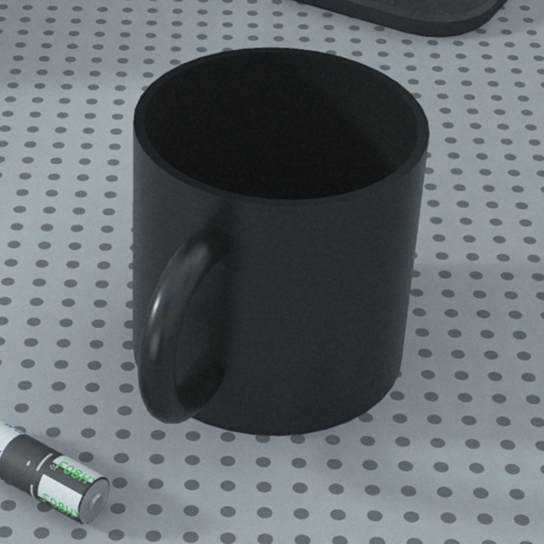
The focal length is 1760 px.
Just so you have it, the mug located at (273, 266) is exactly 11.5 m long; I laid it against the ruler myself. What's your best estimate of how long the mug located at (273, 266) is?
About 11.5 centimeters, going by the photo. Is 11.5 m a typo?

